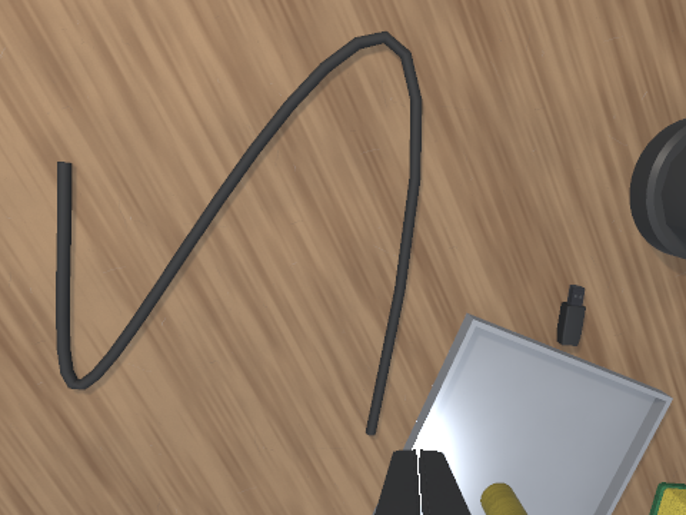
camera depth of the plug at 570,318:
32 centimeters
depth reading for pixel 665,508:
36 centimeters
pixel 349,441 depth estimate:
34 centimeters
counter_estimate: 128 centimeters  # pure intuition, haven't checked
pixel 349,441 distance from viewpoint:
34 centimeters
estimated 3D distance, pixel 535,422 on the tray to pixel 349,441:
12 centimeters
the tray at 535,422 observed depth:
35 centimeters
